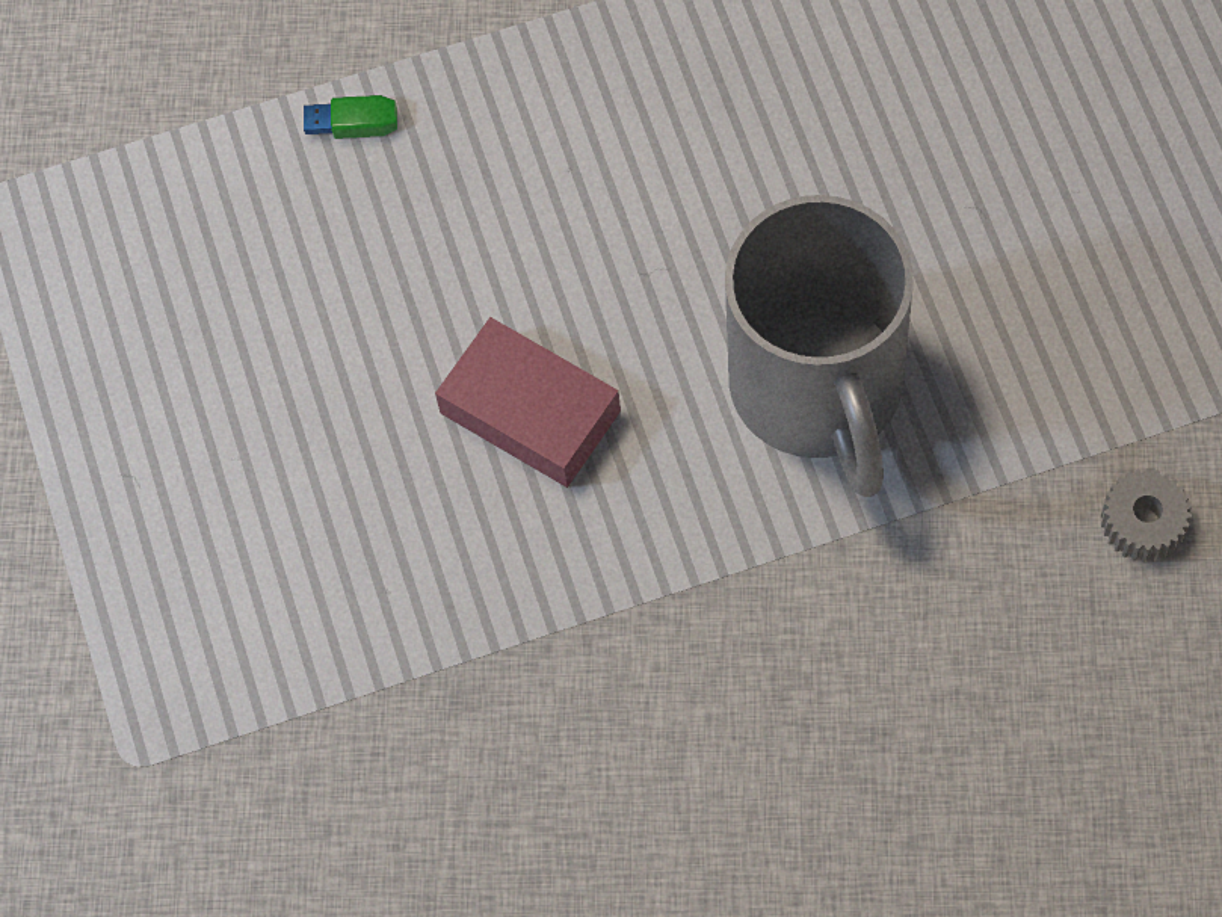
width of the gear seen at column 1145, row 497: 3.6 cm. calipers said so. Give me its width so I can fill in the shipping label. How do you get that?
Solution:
Real span ≈ 3.6 cm (as stated)
There's nothing to calculate: the width is 3.6 cm.
